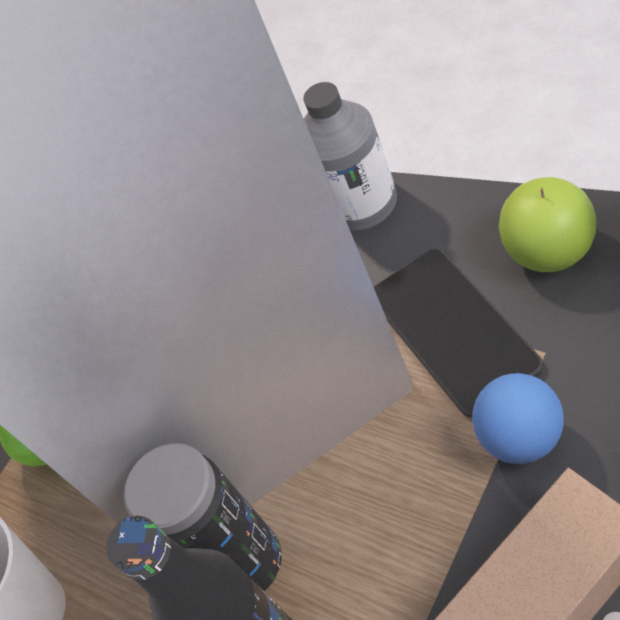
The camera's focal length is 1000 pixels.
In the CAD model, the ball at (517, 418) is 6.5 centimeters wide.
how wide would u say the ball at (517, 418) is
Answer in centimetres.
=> Based on your figure, 6.5 centimeters.
